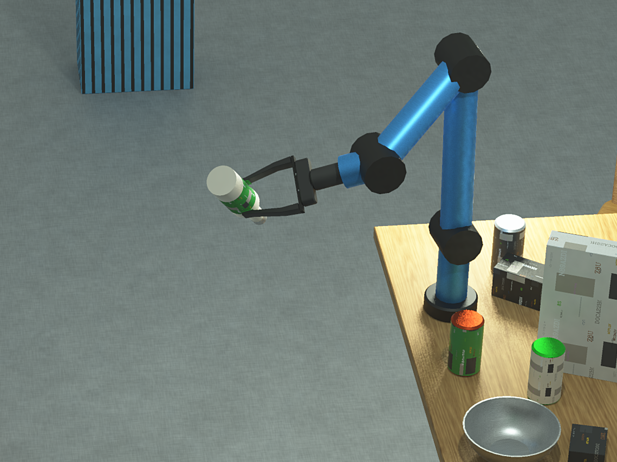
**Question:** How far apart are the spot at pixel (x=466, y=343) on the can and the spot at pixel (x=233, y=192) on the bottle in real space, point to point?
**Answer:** 0.57 m

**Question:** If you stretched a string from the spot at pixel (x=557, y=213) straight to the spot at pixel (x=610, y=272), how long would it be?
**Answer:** 2.39 m

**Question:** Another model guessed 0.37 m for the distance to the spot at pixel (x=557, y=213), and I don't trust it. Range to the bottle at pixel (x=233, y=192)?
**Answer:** 4.88 m

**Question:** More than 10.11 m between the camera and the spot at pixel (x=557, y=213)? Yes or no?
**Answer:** no

